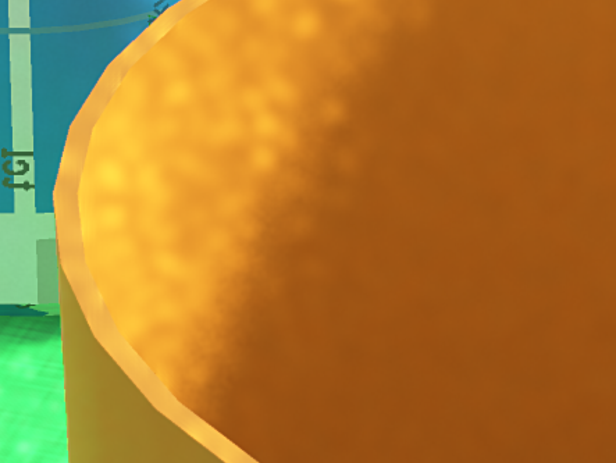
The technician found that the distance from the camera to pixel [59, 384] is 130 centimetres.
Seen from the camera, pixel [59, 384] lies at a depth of 130 centimetres.
